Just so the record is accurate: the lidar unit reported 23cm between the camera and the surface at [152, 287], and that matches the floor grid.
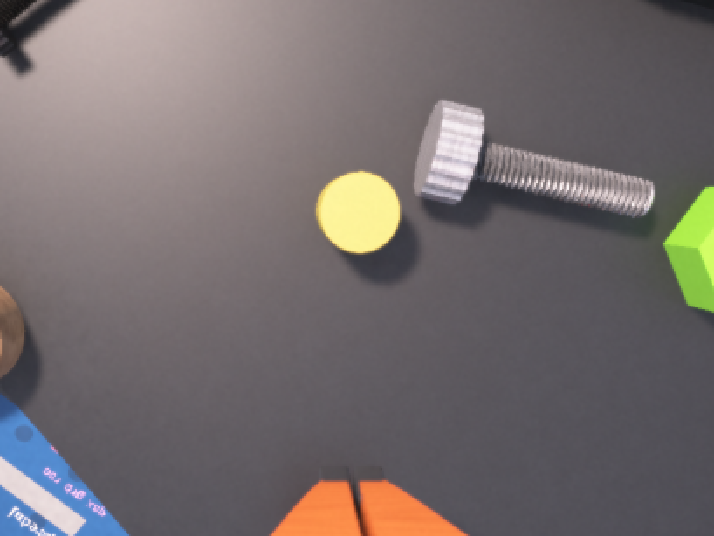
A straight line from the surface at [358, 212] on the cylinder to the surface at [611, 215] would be 9cm long.
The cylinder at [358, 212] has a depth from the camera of 21cm.
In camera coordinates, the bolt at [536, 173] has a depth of 22cm.
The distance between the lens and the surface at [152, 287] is 23cm.
